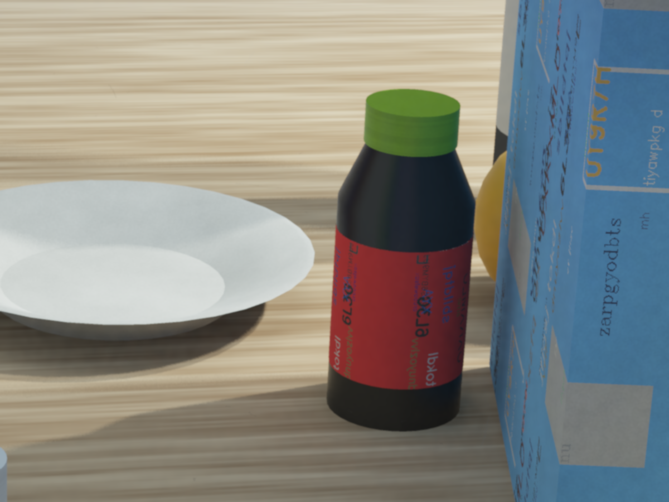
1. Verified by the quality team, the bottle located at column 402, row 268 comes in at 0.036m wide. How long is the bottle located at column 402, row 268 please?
roughly 0.09m
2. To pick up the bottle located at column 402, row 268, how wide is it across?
0.036m
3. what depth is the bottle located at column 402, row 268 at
roughly 0.584m
